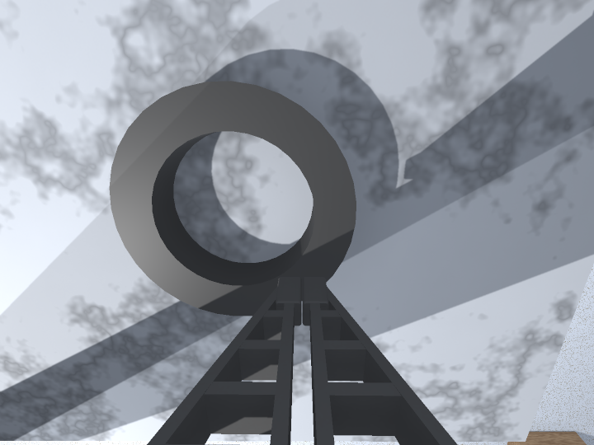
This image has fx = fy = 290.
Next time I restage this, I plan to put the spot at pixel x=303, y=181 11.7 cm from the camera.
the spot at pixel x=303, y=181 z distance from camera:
15.3 cm
